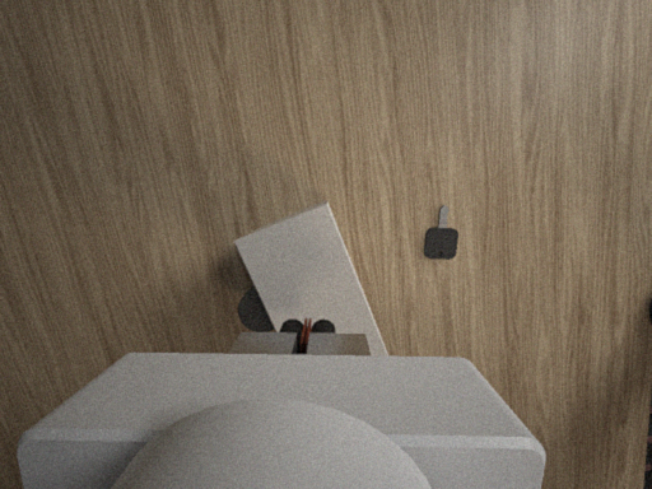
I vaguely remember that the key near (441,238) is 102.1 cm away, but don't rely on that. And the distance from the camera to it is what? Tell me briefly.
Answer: Relative to the camera, the key near (441,238) sits at a depth of 24.1 cm.
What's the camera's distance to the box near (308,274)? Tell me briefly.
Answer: The range from the camera to the box near (308,274) is 15.7 cm.
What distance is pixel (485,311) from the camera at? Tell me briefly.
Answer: The z-distance from the camera to pixel (485,311) is 25.7 cm.
